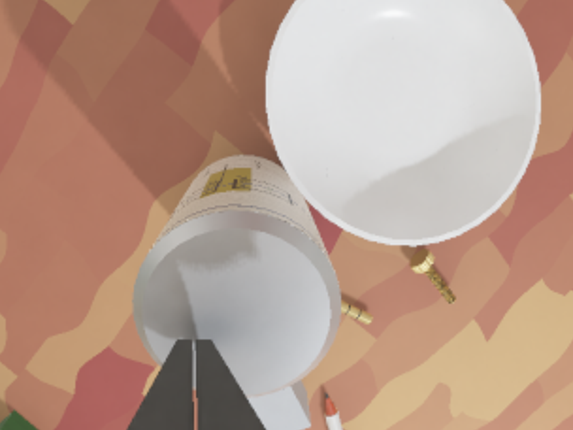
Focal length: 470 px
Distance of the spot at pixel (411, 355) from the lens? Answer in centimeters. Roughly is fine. 29
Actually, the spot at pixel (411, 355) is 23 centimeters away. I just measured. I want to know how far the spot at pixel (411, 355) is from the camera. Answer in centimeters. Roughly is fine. 23
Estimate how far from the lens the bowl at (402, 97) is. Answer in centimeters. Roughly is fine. 19
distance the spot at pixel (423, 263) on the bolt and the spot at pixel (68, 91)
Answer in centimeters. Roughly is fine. 17
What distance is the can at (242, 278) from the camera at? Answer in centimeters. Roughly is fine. 11
